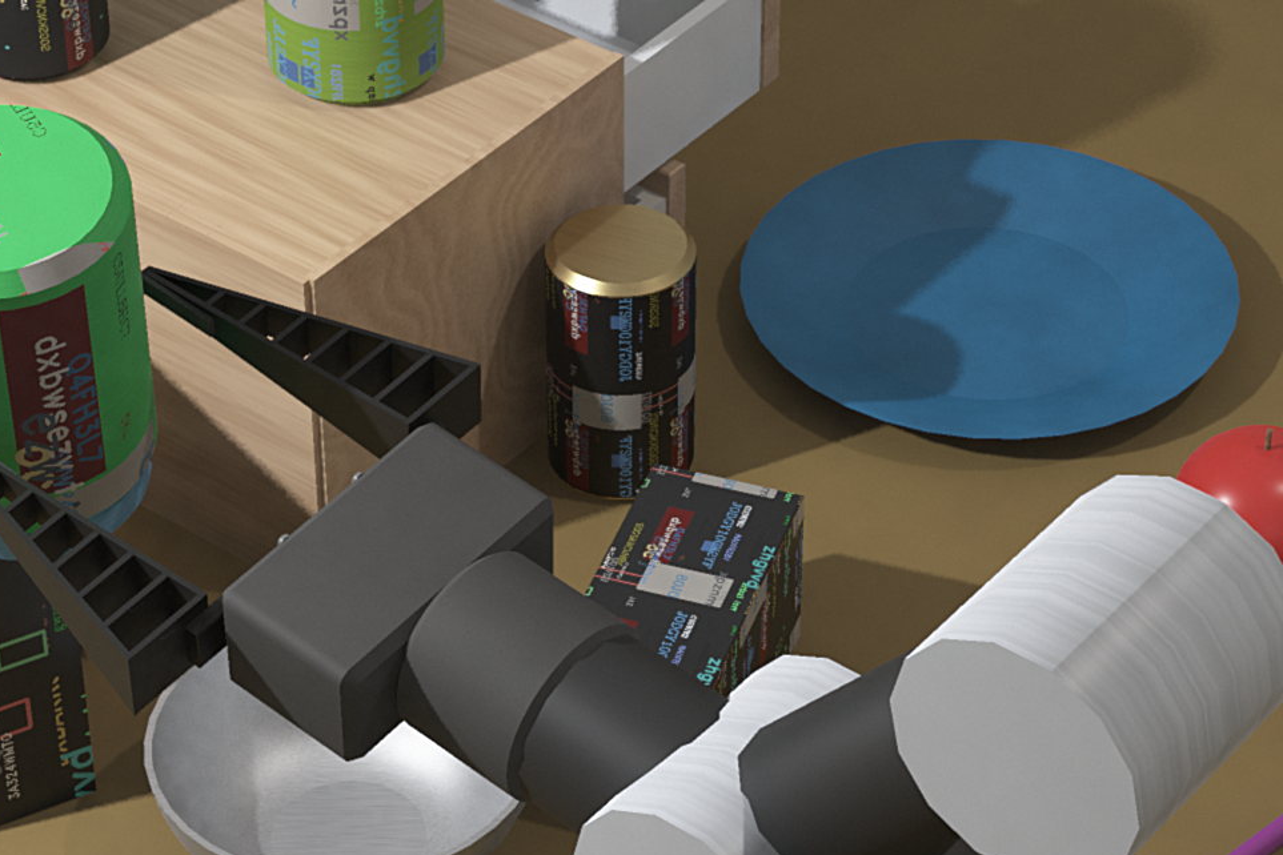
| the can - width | 0.06 metres |
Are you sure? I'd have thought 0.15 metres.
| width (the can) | 0.06 metres |
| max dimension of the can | 0.13 metres |
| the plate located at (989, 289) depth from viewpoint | 1.98 metres |
